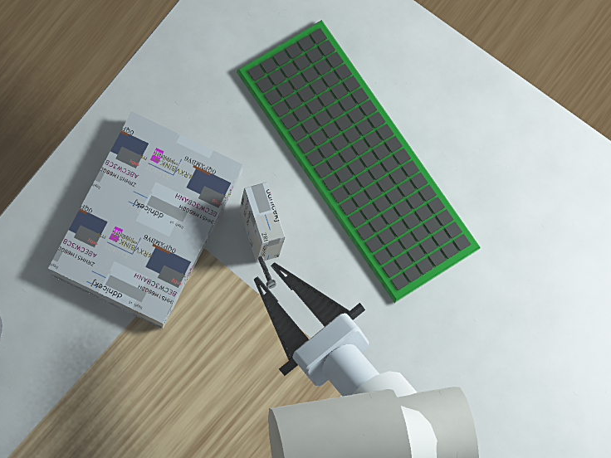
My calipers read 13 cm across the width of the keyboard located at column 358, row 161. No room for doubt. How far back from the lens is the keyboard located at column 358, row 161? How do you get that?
Physical span = 13.0 cm (given)
Edges: (316, 188), (399, 131)
Span in the image = √((399 - 316)² + (188 - 131)²) = 101 px
Focal length ≈ 1660 px
Distance = focal length · physical span / span in the image = 1660 · 13.0 / 101 = 213.7 cm
